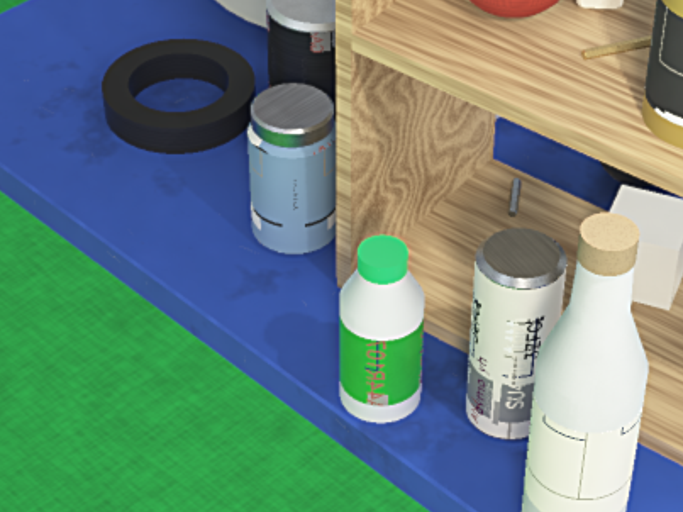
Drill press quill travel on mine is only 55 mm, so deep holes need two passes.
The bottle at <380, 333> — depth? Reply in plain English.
Roughly 1074 mm from the viewpoint.
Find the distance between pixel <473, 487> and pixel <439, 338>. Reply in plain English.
Somewhere around 131 mm.
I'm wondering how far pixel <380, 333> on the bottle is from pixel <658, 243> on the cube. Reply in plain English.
I'd say 206 mm.
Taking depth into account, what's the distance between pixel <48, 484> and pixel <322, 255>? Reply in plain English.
I get 1164 mm.
